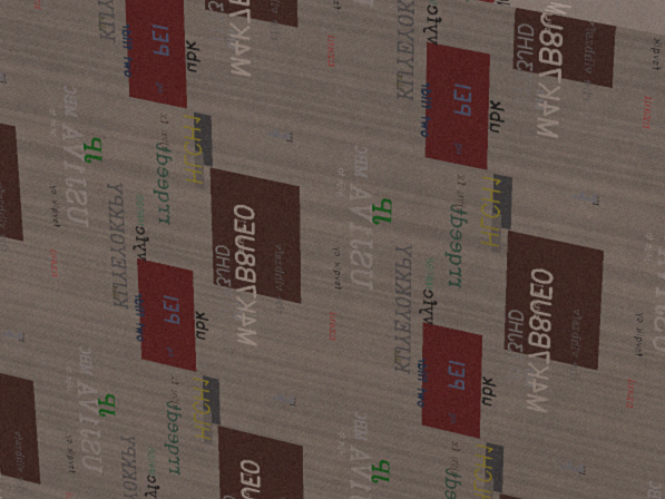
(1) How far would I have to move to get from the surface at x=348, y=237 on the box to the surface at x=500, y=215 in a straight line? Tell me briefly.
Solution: It's about 1.4 inches.
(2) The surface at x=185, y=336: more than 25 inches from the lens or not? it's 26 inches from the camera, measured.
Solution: Yes
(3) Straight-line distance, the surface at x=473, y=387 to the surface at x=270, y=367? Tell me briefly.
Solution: Straight line: 1.9 inches.
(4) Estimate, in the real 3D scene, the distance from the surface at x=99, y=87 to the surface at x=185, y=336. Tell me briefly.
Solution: 2.5 inches
